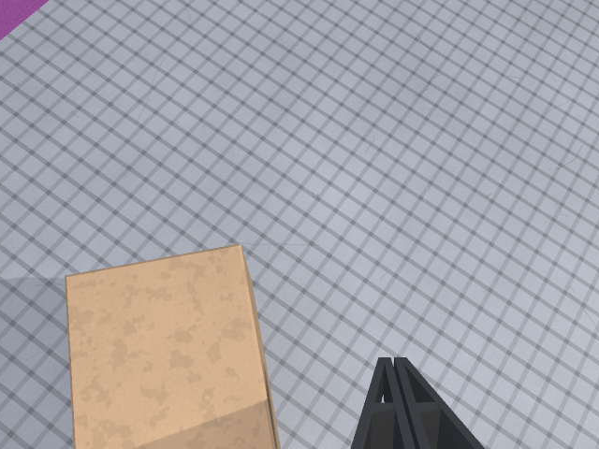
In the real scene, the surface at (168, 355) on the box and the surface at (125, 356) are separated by 11 mm, point to point.
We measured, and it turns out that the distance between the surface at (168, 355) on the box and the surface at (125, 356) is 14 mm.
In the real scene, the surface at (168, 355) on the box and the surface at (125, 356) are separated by 14 mm, point to point.
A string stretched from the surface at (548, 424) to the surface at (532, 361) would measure 30 mm.
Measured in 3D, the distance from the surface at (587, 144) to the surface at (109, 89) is 288 mm.
